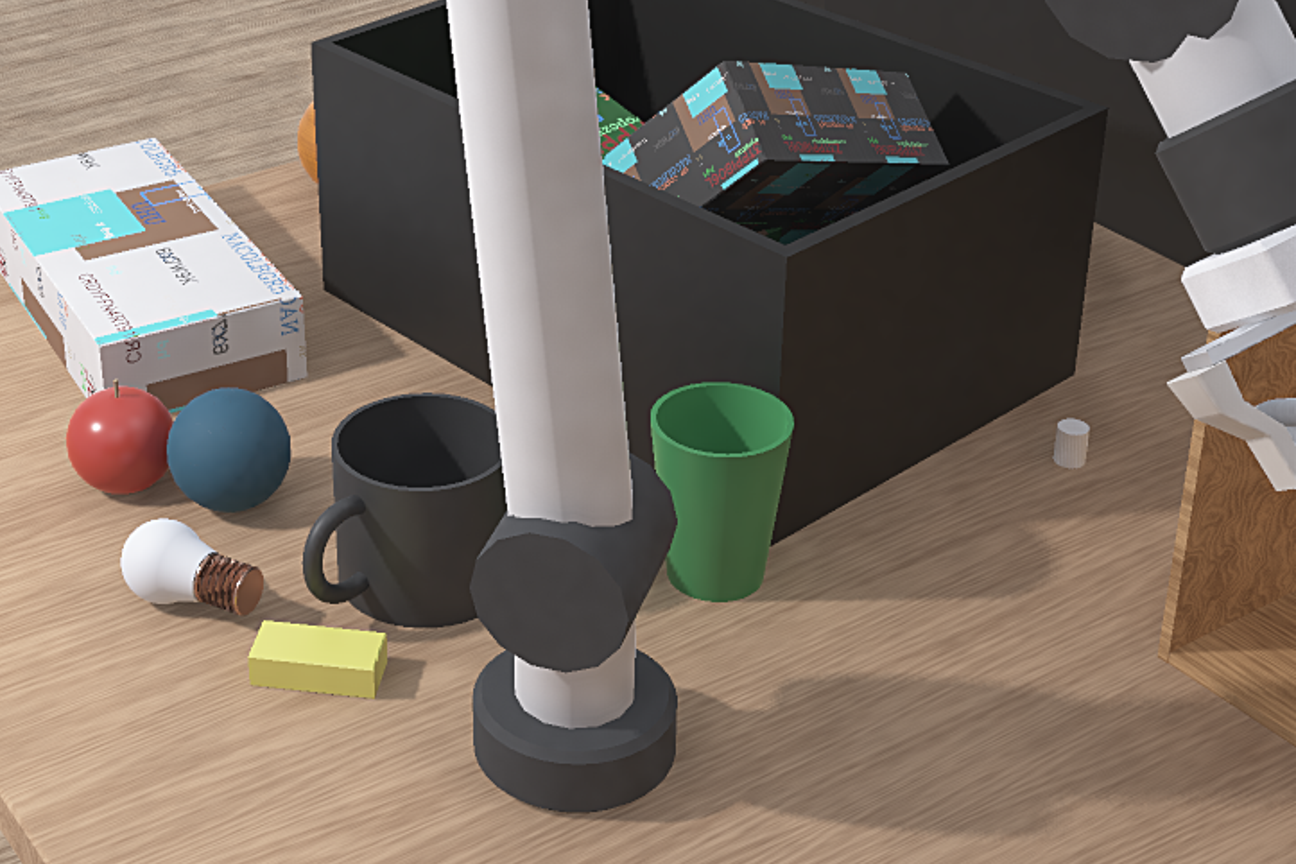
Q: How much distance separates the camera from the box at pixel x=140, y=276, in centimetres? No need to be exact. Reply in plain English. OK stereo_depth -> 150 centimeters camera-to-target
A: The range from the camera to the box at pixel x=140, y=276 is 150 centimeters.
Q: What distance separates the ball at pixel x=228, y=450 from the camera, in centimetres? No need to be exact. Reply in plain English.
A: The ball at pixel x=228, y=450 is at a depth of 132 centimeters.
